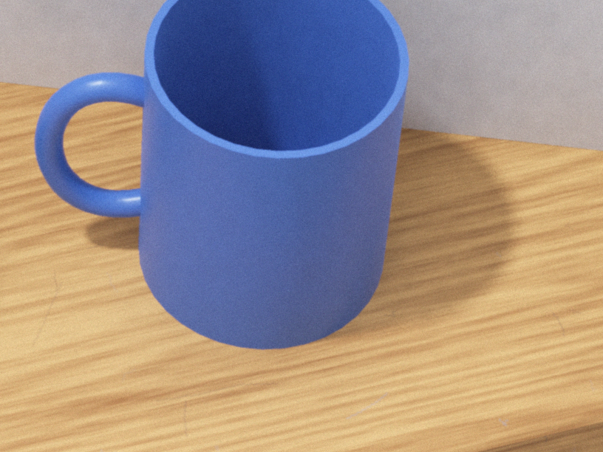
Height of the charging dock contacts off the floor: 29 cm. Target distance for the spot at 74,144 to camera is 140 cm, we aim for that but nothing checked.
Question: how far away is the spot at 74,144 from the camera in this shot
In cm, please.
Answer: The camera sees the spot at 74,144 at a depth of 114.3 cm.

